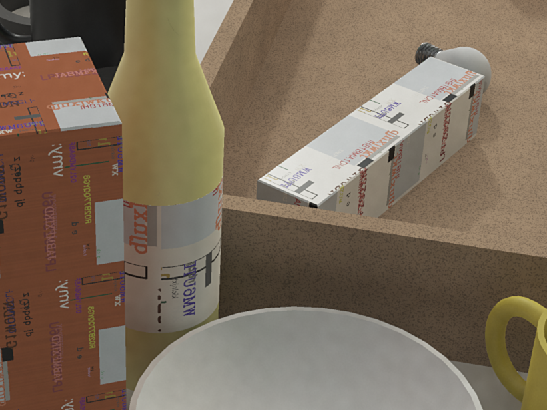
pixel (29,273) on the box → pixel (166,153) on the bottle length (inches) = 4
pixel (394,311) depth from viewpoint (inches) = 29
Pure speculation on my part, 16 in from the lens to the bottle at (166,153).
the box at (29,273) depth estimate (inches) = 22
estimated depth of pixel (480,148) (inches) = 36
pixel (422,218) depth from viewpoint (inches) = 33
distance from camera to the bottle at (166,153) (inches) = 25
